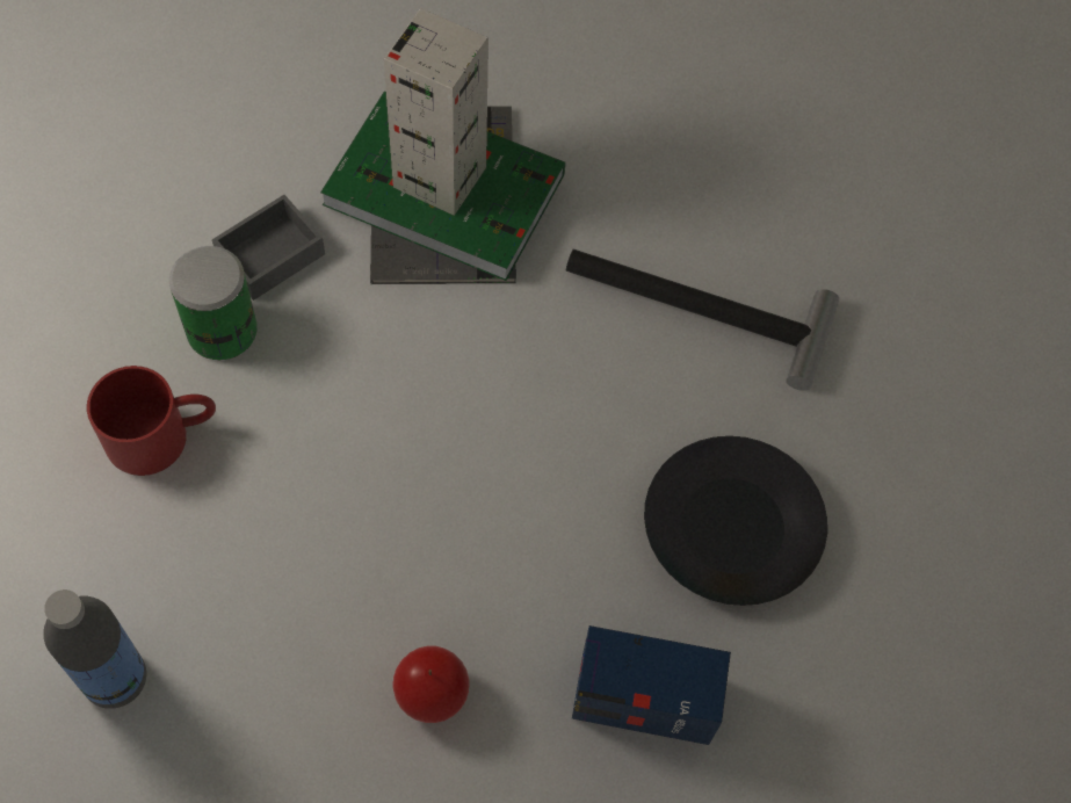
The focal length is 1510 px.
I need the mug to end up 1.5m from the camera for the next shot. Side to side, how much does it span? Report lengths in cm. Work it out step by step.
Distance from the camera ≈ 148.7 cm
Opposite edges: (99, 380), (183, 448)
Apparent size = √((183 − 99)² + (448 − 380)²) = 108 px
Actual size = distance from the camera × apparent size ÷ focal length = 148.7 × 108 ÷ 1510 = 10.6 cm
